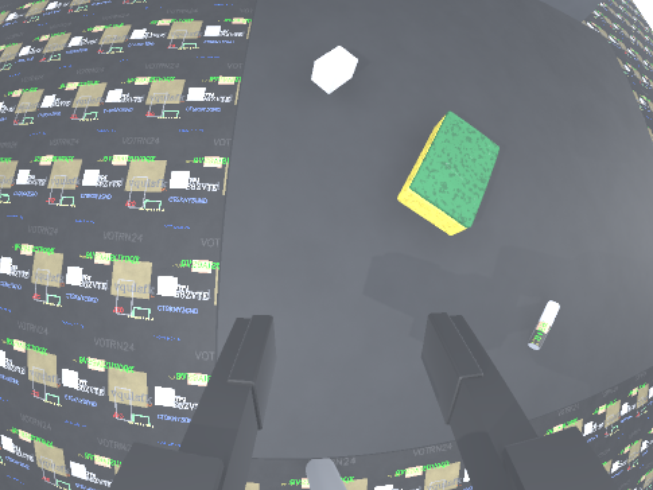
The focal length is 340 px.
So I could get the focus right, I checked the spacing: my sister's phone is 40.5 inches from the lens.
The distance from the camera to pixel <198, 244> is 37.4 inches.
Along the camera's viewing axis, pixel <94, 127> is 37.6 inches out.
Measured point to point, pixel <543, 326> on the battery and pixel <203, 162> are 39.4 inches apart.
